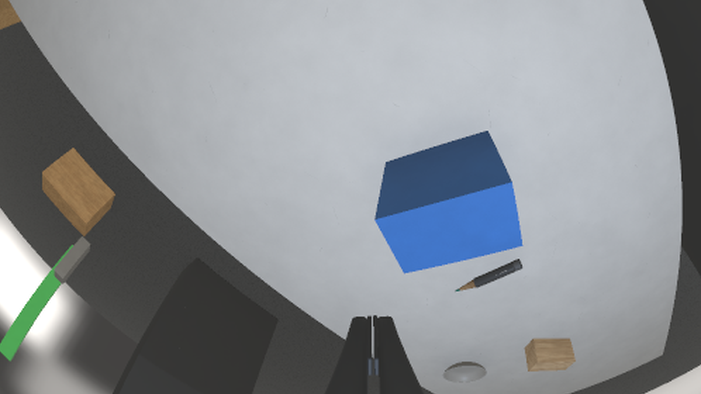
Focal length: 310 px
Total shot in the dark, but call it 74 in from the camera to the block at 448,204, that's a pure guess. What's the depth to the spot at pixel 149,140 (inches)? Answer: 13
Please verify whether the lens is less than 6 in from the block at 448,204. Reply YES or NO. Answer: NO
